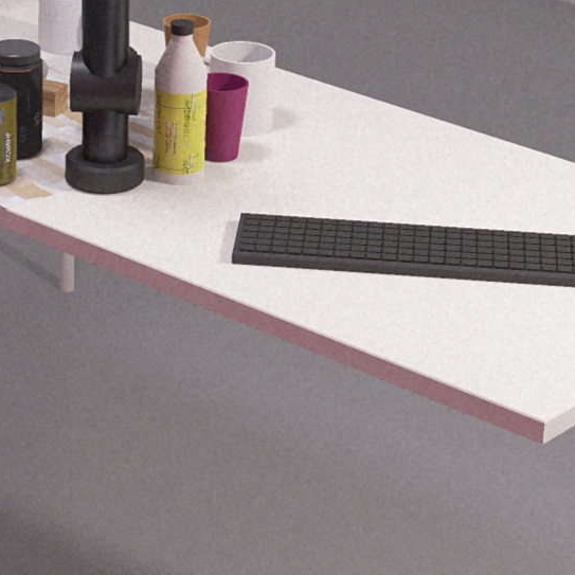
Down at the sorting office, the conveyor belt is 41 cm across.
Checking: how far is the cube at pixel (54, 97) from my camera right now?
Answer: approx. 361 cm
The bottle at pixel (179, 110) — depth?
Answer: approx. 337 cm
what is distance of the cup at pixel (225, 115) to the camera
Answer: approx. 345 cm
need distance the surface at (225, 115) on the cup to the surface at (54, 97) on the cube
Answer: approx. 28 cm
